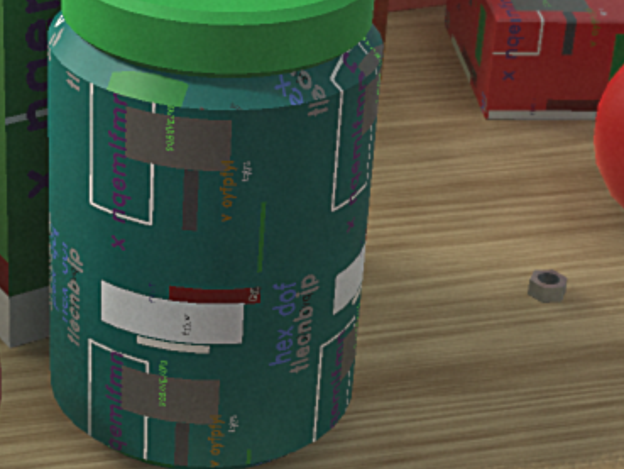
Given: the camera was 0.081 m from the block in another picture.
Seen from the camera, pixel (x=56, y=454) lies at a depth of 0.44 m.
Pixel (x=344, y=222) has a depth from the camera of 0.42 m.
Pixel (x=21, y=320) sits 0.48 m from the camera.
